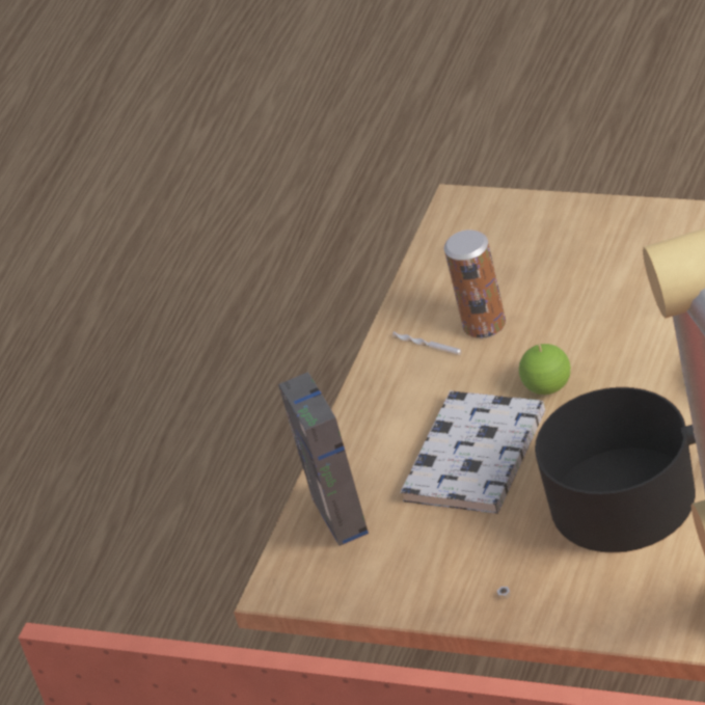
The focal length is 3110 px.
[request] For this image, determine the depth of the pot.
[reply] 353 cm.
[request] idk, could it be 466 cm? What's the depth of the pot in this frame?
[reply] 353 cm.
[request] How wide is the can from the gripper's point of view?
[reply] 5 cm.
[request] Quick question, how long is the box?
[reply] 20 cm.
